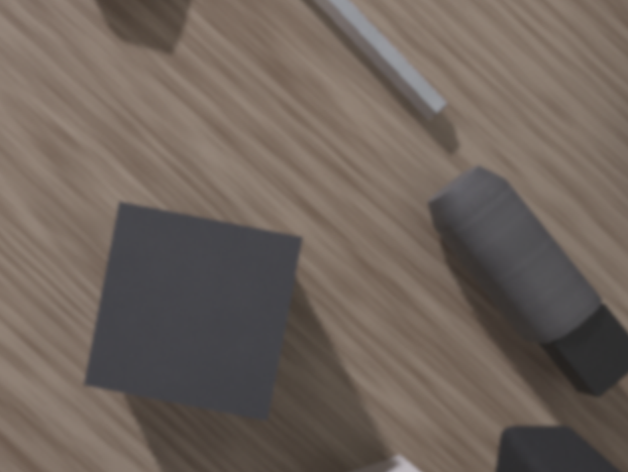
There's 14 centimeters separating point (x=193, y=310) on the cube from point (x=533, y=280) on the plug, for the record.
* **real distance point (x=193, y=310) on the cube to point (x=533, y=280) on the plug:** 14 centimeters.
